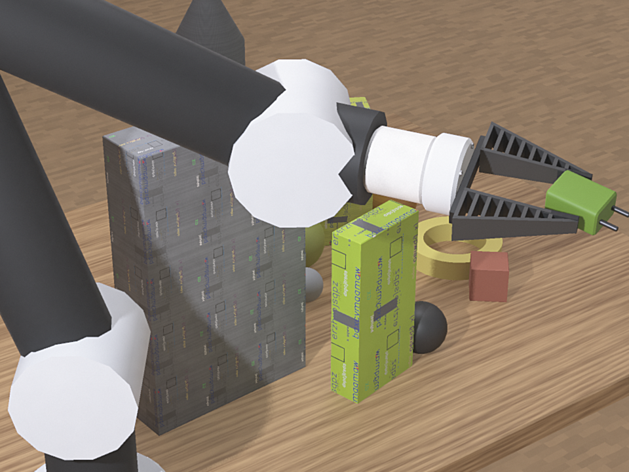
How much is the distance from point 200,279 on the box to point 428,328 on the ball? Just about 10.7 inches.
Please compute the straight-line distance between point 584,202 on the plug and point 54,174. Looks like 108.2 inches.
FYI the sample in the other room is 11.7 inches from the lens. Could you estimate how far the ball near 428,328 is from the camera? Close to 56.7 inches.
